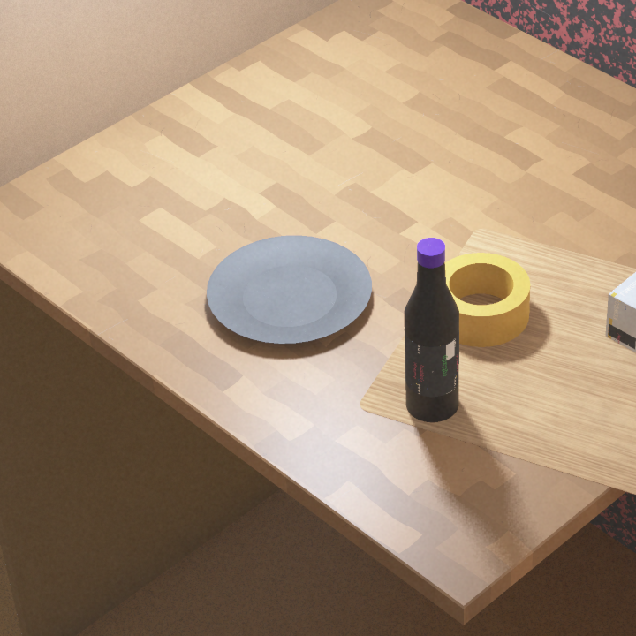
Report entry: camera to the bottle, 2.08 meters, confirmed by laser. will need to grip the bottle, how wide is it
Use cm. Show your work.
Distance from the camera = 208.0 cm (given)
Endpoints: (405, 329), (458, 329)
Span in the image = 458 - 405 = 53 px
Focal length: about 1920 px
Actual span = distance from the camera * span in the image / focal length = 208.0 * 53 / 1920 = 5.7 cm
